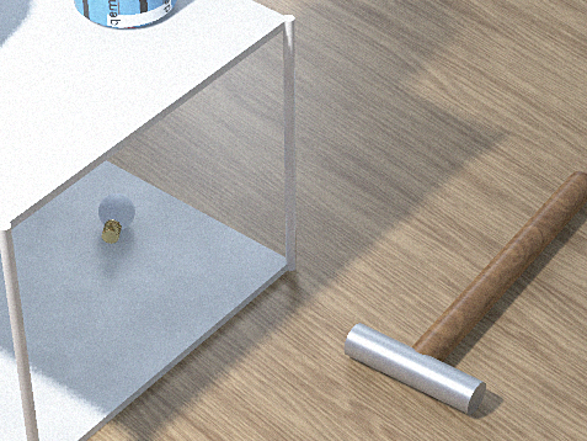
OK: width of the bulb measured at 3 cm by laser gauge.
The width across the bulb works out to 3 cm.
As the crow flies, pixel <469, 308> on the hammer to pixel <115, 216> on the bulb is 34 cm.
